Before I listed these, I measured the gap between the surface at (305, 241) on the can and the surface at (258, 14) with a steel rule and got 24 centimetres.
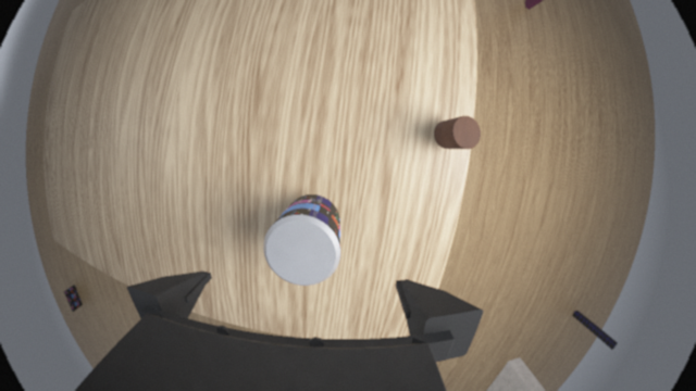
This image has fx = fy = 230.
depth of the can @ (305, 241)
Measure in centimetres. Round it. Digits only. 15
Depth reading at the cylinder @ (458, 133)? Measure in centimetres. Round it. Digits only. 18
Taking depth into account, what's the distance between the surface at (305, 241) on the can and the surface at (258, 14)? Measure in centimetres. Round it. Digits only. 24
